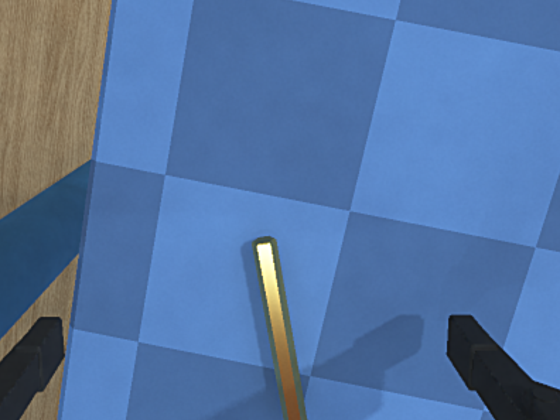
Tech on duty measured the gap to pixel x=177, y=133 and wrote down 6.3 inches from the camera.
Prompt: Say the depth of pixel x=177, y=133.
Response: 6.3 inches

